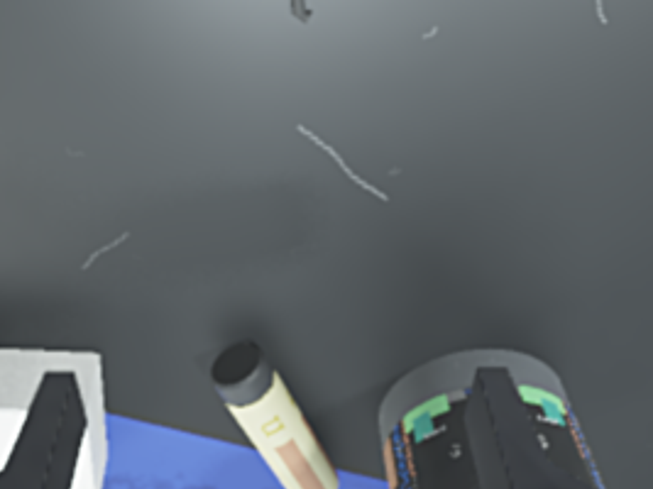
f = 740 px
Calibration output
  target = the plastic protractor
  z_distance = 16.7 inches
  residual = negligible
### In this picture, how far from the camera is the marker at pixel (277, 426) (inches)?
9.2 inches.

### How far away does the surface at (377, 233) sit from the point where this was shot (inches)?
8.3 inches.

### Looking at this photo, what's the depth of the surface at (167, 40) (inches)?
6.7 inches.

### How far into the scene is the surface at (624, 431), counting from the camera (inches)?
10.9 inches.

